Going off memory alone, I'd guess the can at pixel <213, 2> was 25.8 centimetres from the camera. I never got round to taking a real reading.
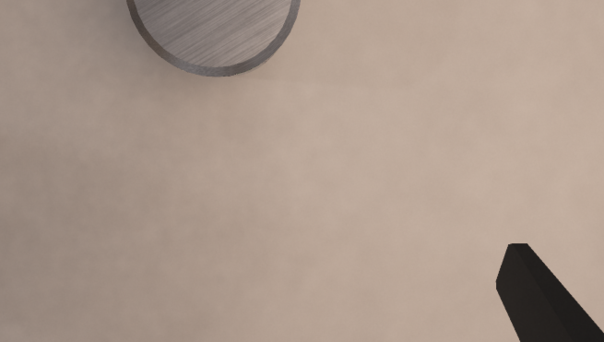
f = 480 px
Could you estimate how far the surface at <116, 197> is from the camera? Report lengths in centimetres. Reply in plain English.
The camera is 32 centimetres from the surface at <116, 197>.

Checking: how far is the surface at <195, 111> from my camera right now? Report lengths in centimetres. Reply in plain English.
Depth: 31.4 centimetres.

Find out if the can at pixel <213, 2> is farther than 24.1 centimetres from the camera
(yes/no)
No.

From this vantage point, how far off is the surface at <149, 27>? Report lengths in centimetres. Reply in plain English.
I'd say 19.8 centimetres.

